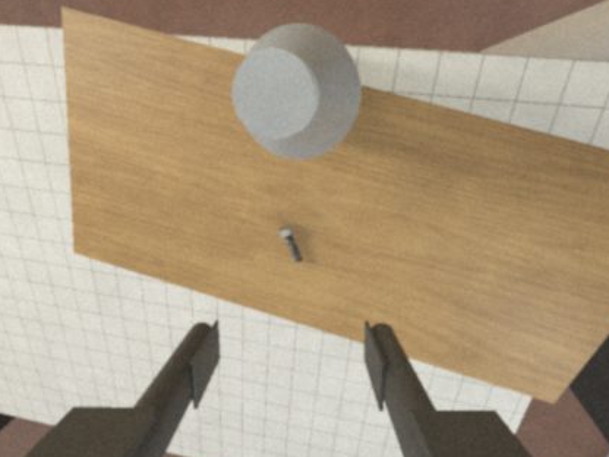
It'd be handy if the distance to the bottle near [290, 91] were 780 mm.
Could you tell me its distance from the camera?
119 mm
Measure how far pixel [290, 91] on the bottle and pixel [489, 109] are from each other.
195 mm
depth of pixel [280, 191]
296 mm
